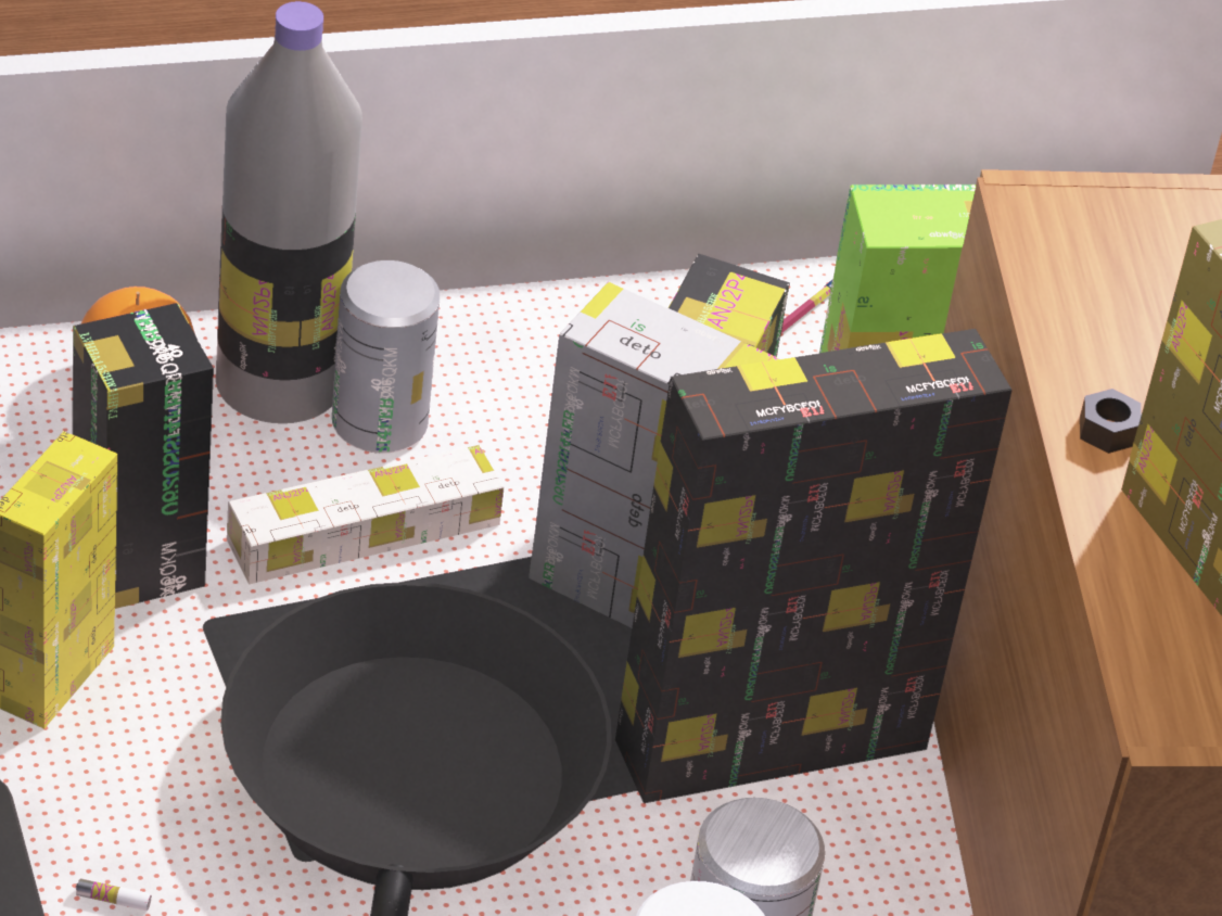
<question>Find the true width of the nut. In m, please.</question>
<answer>0.03</answer>
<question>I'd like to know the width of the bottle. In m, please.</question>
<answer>0.09</answer>
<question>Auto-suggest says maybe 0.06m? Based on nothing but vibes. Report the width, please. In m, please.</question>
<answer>0.09</answer>
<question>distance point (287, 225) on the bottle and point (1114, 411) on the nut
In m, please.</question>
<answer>0.58</answer>
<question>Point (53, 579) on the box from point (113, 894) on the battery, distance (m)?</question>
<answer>0.19</answer>
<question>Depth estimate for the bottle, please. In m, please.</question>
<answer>2.42</answer>
